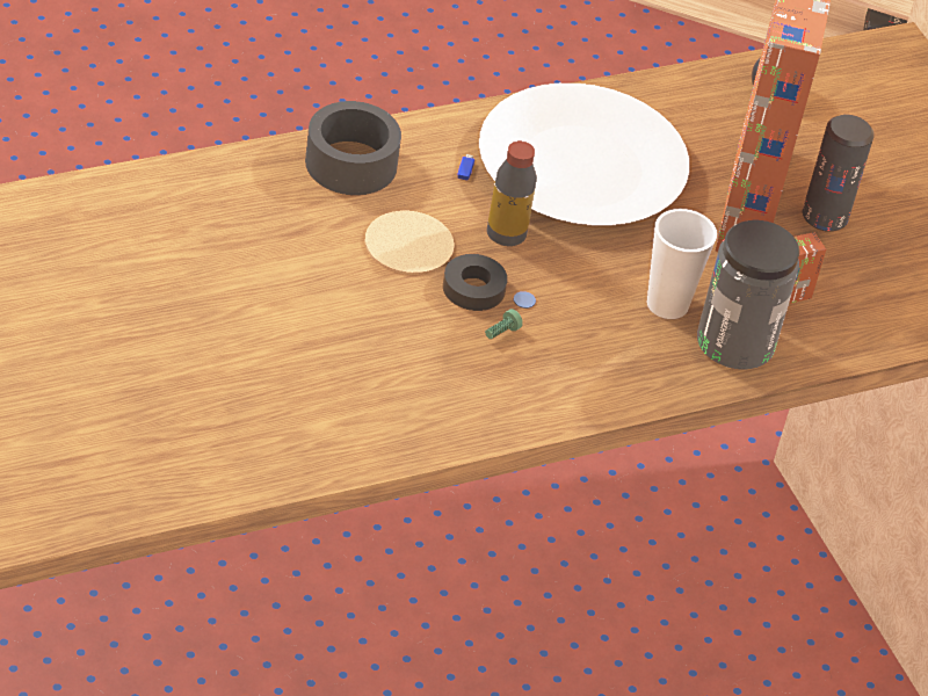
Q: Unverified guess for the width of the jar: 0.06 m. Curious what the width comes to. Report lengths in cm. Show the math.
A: Distance ~ 278.7 cm
Endpoints: (710, 284), (786, 304)
Size in the image = sqrt((786 - 710)**2 + (304 - 284)**2) = 79 px
Focal length ~ 2690 px
Physical size = distance * size in the image / focal length = 278.7 * 79 / 2690 = 8.2 cm
